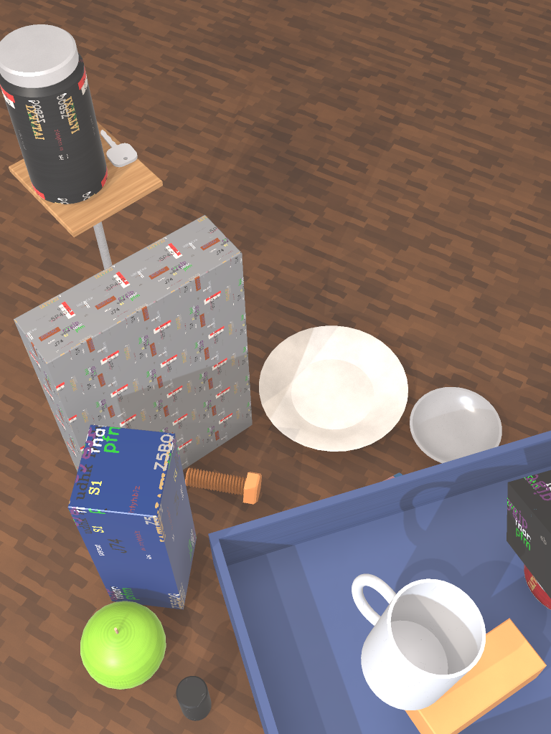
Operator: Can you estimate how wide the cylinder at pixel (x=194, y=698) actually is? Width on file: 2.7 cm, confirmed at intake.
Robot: 2.7 cm
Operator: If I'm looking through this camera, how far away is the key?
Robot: 84.7 cm
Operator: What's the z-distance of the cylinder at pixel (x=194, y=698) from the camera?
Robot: 78.6 cm
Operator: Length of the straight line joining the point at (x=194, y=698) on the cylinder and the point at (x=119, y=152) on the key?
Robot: 49.8 cm
